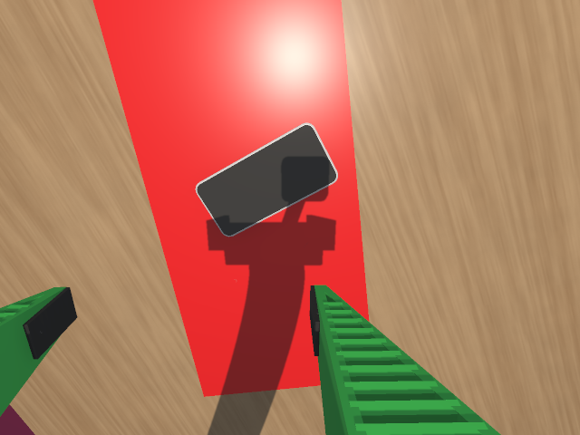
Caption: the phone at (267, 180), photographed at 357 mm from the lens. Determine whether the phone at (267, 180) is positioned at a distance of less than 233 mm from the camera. no
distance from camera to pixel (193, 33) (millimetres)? 324 mm.
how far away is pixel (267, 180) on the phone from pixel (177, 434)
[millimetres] I get 398 mm.
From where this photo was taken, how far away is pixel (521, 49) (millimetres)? That's 321 mm.
